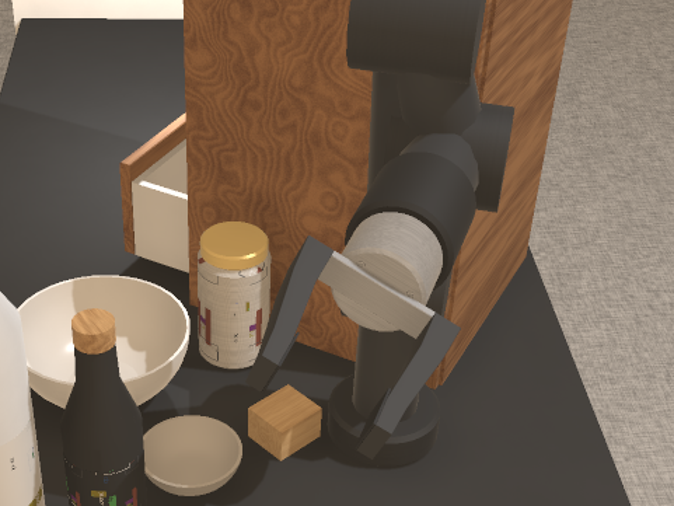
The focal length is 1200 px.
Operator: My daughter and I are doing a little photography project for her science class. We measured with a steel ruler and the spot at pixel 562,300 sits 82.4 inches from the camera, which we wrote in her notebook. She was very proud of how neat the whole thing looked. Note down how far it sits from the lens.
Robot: 82.4 inches
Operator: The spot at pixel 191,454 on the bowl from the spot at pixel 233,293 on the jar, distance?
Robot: 5.1 inches
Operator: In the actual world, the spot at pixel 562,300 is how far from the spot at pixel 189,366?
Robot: 47.8 inches
